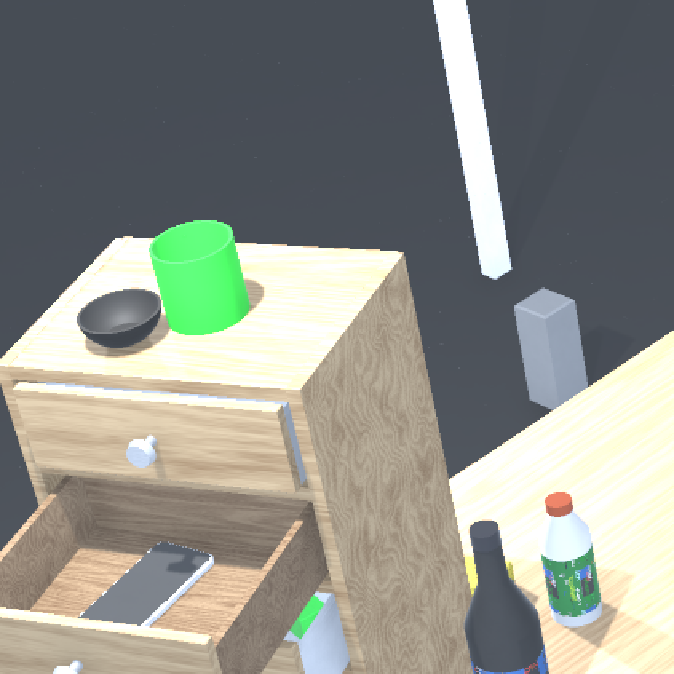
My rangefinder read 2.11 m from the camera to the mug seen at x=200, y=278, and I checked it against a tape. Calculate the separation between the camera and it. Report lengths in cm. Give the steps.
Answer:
Distance ≈ 211.0 cm (from the question)
Answer: 211.0 cm
